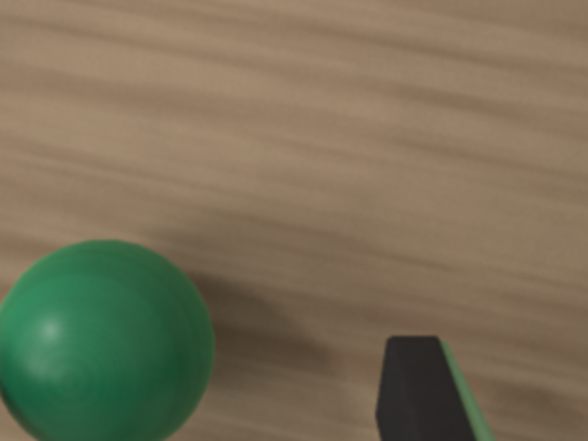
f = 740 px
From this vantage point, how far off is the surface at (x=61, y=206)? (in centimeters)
16 cm
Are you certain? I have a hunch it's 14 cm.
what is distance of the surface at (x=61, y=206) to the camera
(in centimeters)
16 cm
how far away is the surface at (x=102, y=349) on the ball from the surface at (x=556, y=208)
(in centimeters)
9.6 cm
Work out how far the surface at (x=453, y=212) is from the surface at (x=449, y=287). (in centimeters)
1.6 cm
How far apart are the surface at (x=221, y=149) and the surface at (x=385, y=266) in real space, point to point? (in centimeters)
4.3 cm
